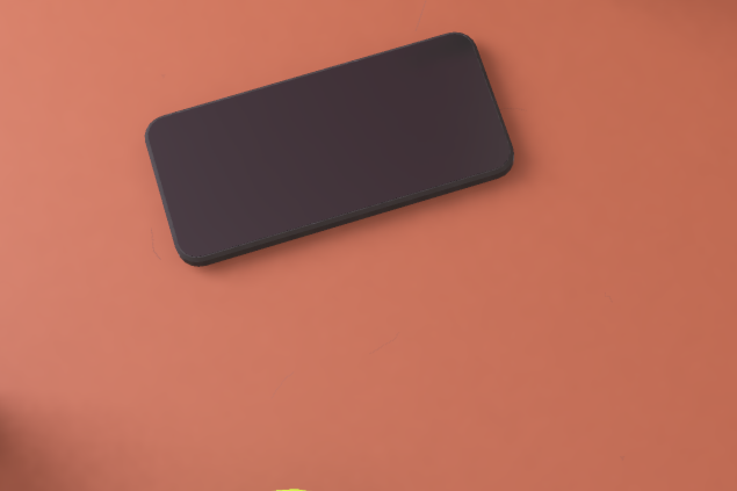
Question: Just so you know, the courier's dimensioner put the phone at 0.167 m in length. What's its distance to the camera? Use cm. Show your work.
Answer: True span ≈ 16.7 cm (as stated)
Endpoints: (161, 197), (496, 100)
Span in the image = √((496 − 161)² + (197 − 100)²) = 349 px
Focal length ≈ 1810 px
Distance from the camera = focal length × true span / span in the image = 1810 × 16.7 / 349 = 86.6 cm
